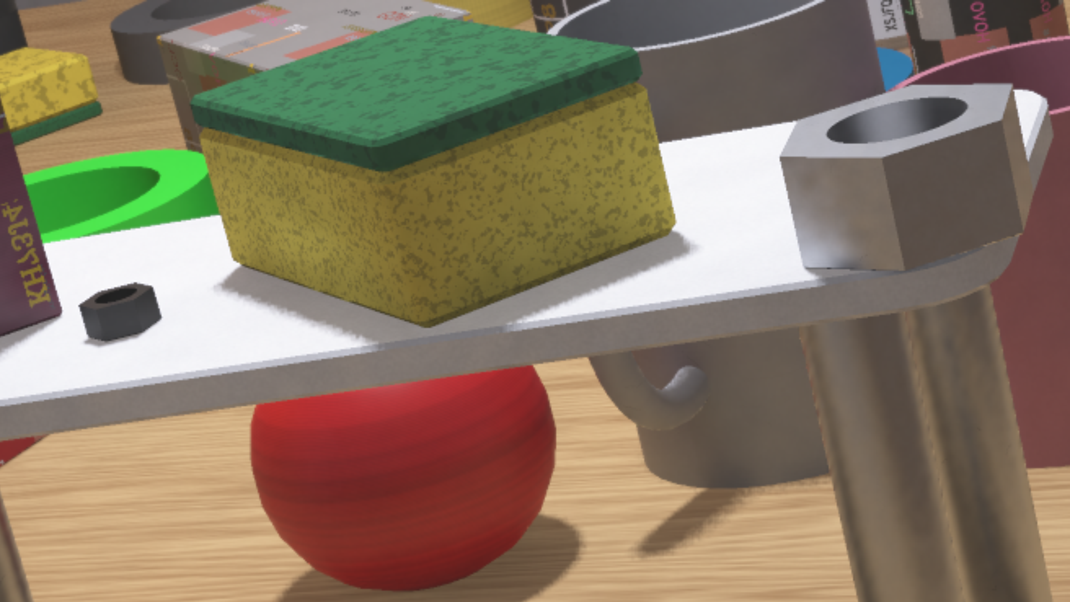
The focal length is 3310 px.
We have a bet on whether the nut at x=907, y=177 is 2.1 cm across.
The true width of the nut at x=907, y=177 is 4.1 cm.
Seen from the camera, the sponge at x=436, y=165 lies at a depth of 58.3 cm.
